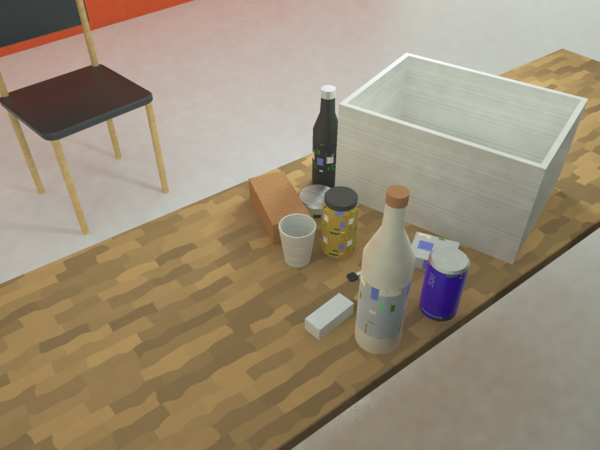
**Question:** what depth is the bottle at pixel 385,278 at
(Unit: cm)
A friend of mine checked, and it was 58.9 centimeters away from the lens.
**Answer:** 58.9 centimeters.

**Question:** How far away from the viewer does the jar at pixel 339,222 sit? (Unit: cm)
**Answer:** 75.4 centimeters.

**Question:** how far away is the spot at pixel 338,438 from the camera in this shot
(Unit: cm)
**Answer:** 114.8 centimeters.

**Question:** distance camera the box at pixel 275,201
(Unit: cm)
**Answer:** 84.4 centimeters.

